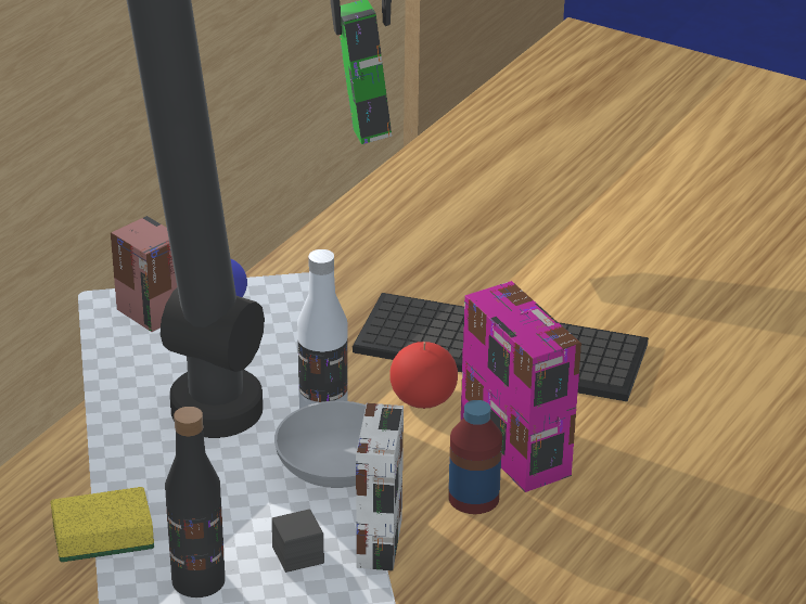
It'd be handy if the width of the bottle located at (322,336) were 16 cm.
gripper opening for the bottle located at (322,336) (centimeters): 6
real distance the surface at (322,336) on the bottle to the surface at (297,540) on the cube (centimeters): 28
